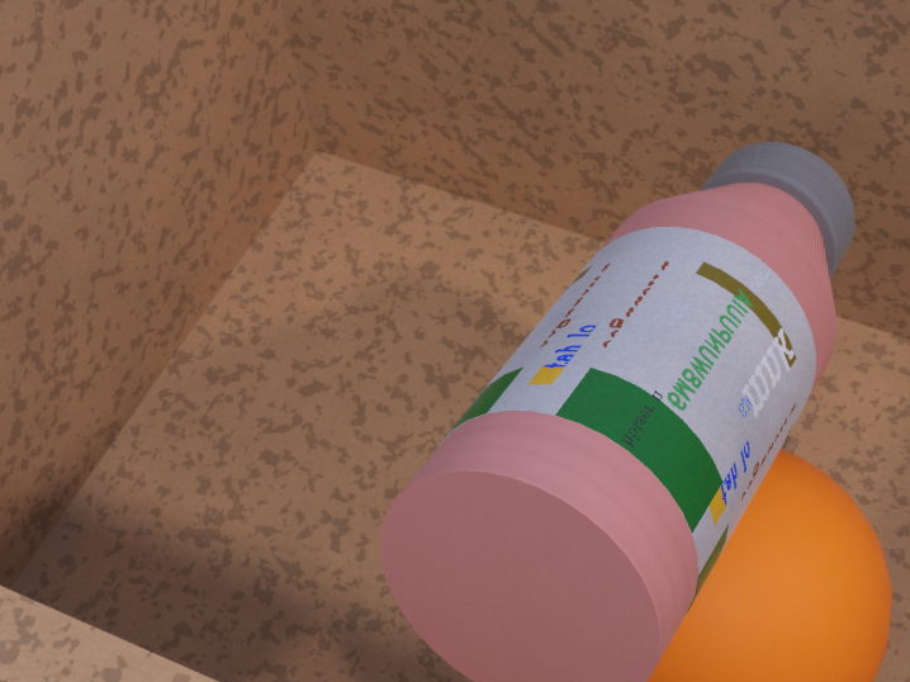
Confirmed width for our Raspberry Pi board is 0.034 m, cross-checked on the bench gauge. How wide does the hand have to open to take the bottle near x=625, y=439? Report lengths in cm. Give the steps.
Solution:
Depth ≈ 24.8 cm
Edge pixels: (534, 330), (748, 502)
Span in the image = √((748 − 534)² + (502 − 330)²) = 275 px
Focal length ≈ 1610 px
True span = depth × span in the image / focal length = 24.8 × 275 / 1610 = 4.2 cm
